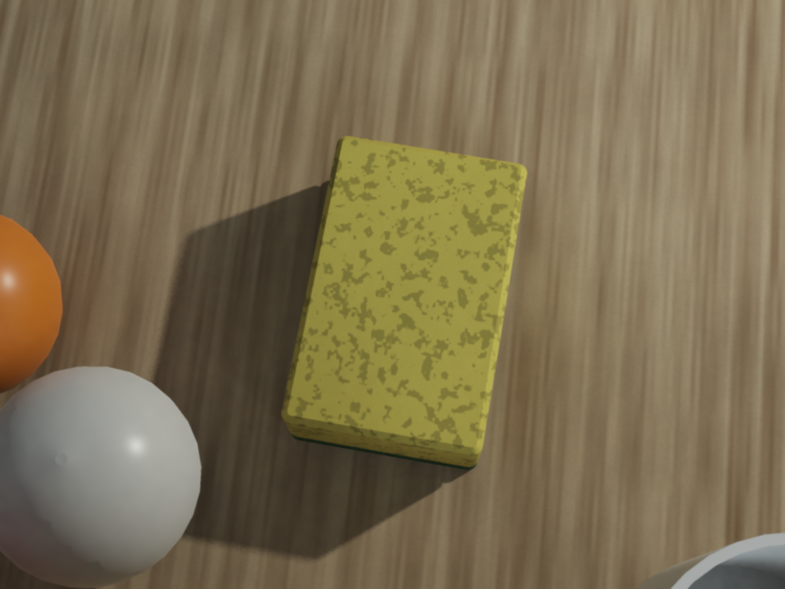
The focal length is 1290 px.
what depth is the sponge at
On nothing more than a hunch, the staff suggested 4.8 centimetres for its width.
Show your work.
Actual size ~ 6.2 cm
Edge pixels: (308, 286), (503, 318)
Apparent size = sqrt((503 - 308)**2 + (318 - 286)**2) = 198 px
Depth = focal length * actual size / apparent size = 1290 * 6.2 / 198 = 40.4 cm
